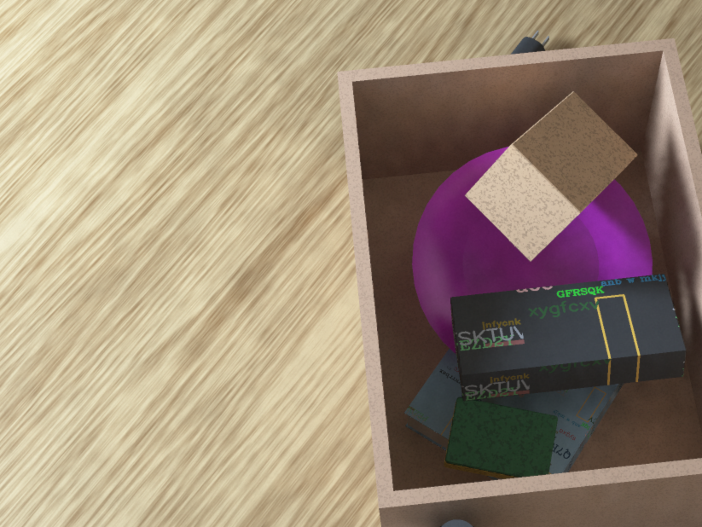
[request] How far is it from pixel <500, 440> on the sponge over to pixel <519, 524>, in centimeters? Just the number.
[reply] 8
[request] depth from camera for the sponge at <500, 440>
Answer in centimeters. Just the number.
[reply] 120
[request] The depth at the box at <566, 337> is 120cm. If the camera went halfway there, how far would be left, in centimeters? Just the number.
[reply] 60
